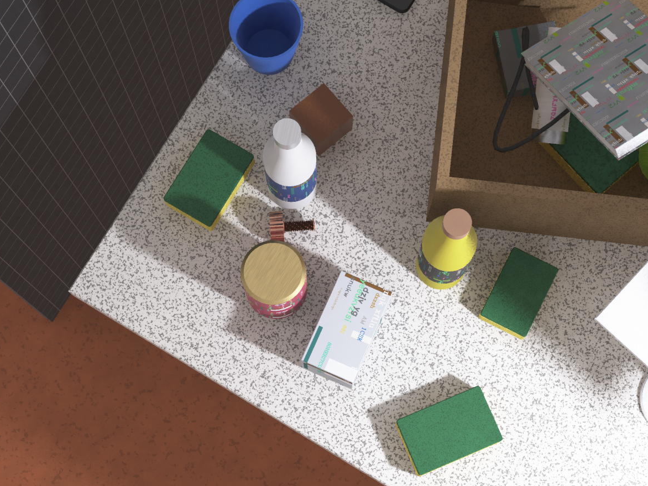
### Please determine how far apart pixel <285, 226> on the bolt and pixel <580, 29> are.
Estimated: 41 centimeters.

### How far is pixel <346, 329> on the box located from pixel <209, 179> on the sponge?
That's roughly 25 centimeters.

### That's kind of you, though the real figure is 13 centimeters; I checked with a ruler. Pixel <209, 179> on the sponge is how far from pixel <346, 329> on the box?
That's given as 13 centimeters.

